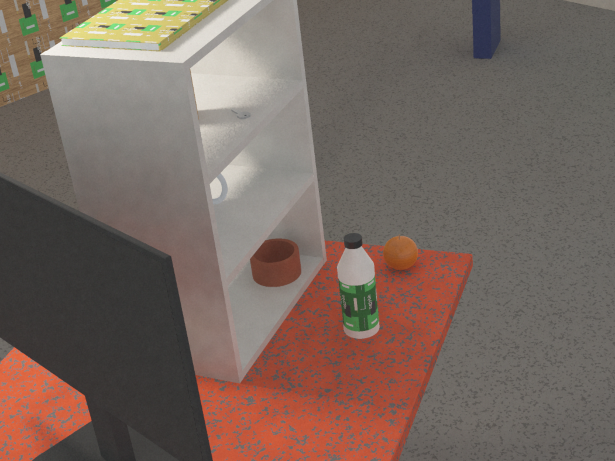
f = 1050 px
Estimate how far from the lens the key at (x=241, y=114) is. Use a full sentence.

Along the camera's viewing axis, the key at (x=241, y=114) is 1.69 meters out.

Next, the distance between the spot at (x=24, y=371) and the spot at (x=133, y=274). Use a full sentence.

The vector from the spot at (x=24, y=371) to the spot at (x=133, y=274) has a length of 0.68 meters.

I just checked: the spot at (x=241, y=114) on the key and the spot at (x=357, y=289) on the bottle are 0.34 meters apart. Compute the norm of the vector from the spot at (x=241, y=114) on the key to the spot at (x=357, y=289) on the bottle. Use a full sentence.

The distance from the spot at (x=241, y=114) on the key to the spot at (x=357, y=289) on the bottle is 0.34 meters.

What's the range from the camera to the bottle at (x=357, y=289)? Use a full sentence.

In camera coordinates, the bottle at (x=357, y=289) has a depth of 1.7 meters.

